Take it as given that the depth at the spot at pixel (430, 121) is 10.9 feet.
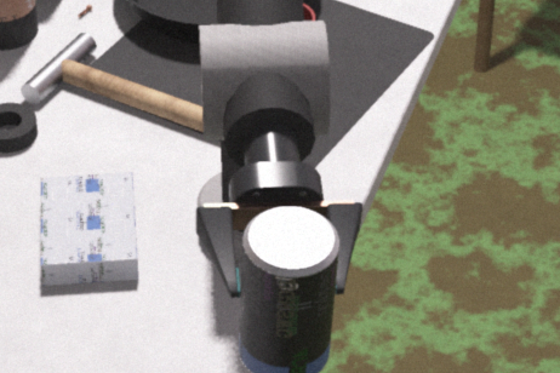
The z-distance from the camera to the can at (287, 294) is 4.1 feet.
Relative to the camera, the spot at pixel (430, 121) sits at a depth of 10.9 feet.
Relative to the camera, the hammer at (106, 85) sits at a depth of 6.5 feet.
